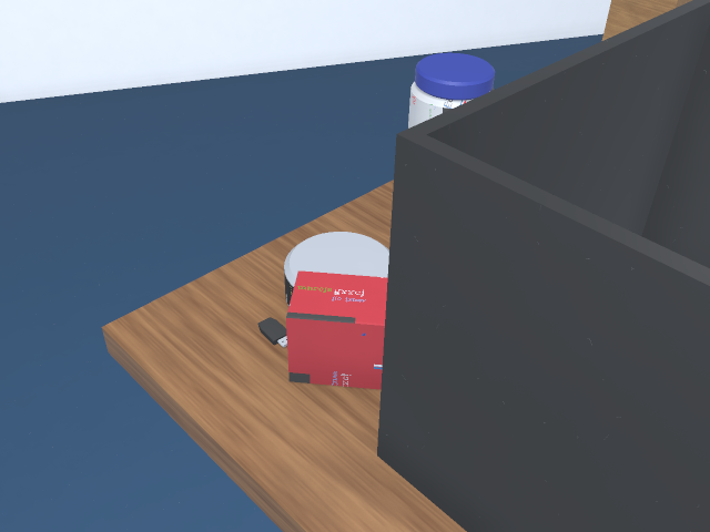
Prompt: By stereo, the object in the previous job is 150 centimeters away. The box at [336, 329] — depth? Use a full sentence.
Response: The box at [336, 329] has a depth from the camera of 46 centimeters.

